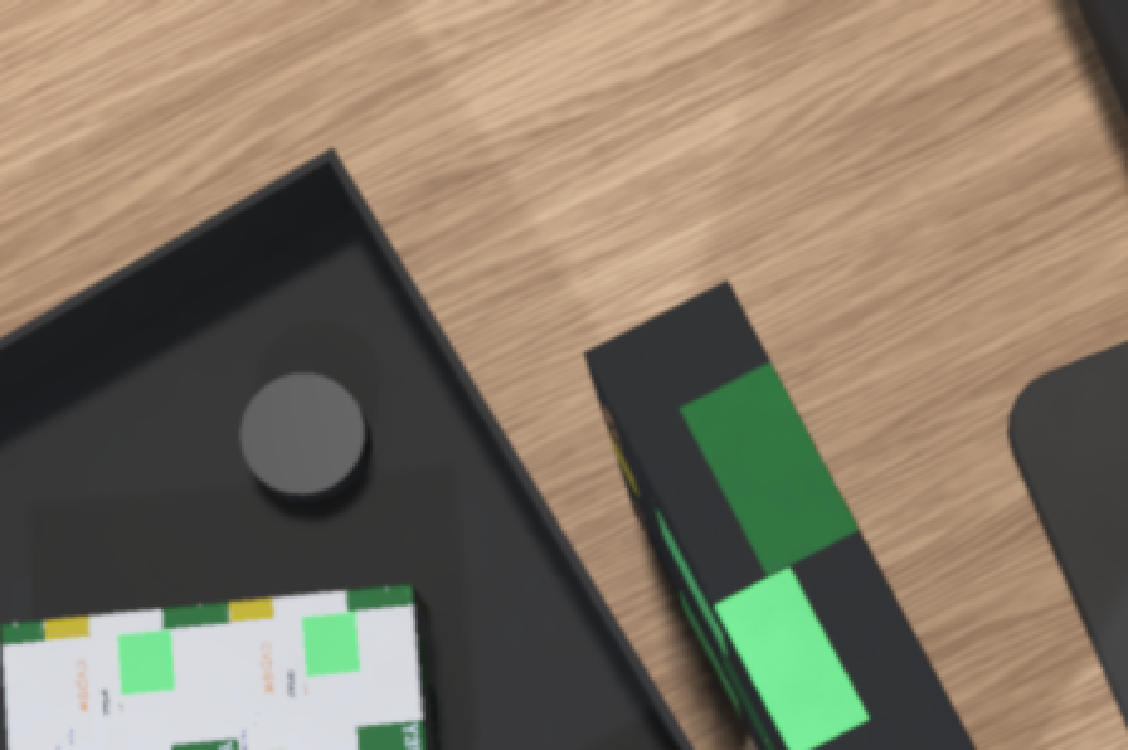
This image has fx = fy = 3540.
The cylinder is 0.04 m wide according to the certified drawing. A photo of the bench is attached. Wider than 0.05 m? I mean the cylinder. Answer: no
